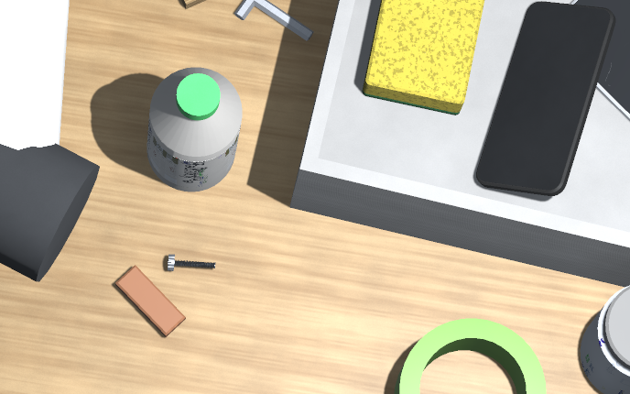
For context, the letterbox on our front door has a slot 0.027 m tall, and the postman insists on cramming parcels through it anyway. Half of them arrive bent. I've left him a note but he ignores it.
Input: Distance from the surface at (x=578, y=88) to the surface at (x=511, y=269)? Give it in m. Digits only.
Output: 0.14
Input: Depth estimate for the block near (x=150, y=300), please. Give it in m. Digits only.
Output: 2.48
